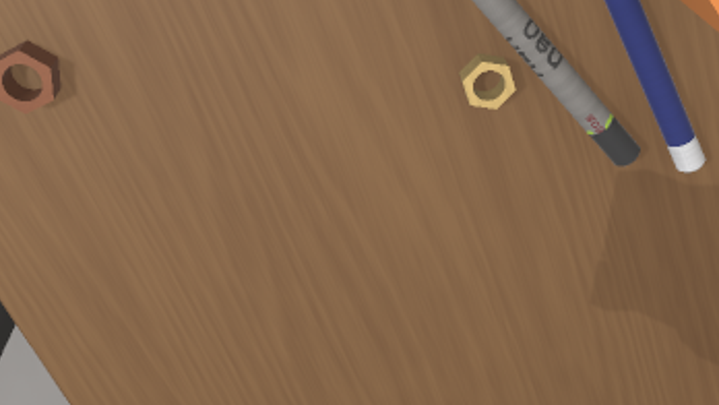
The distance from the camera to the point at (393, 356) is 30 centimeters.
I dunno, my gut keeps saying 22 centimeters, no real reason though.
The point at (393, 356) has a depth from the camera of 30 centimeters.
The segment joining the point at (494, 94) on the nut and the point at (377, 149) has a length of 4 centimeters.
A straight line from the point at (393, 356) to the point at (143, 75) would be 12 centimeters long.
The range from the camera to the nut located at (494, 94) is 25 centimeters.
